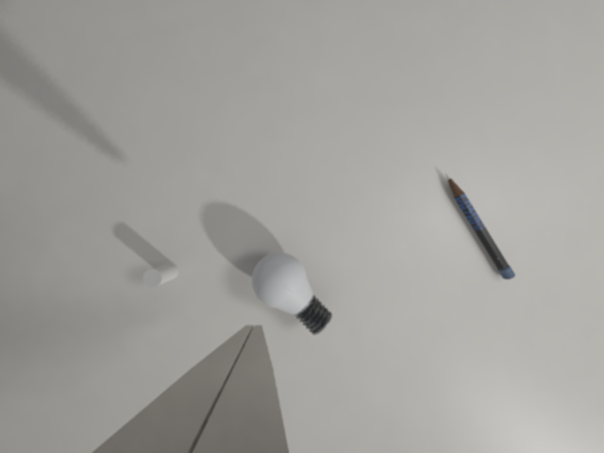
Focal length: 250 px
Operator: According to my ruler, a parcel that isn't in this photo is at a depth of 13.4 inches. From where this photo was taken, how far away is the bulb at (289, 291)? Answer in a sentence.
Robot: Its depth is about 7.8 inches.
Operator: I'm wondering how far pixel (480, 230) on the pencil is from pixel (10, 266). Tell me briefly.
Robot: Somewhere around 17.9 inches.
